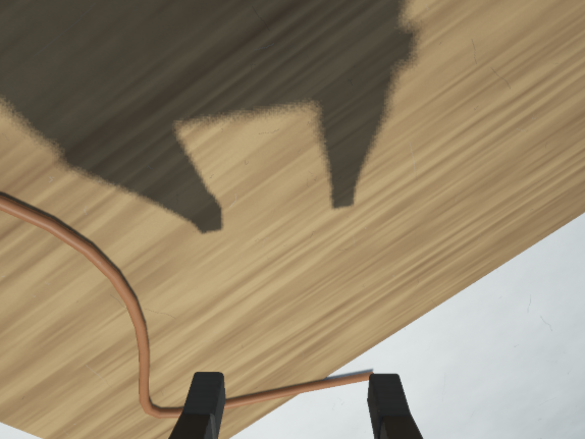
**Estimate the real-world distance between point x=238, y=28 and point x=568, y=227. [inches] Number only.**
9

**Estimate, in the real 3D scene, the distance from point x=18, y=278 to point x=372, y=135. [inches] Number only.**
7

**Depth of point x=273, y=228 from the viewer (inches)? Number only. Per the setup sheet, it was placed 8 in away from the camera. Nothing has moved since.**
8

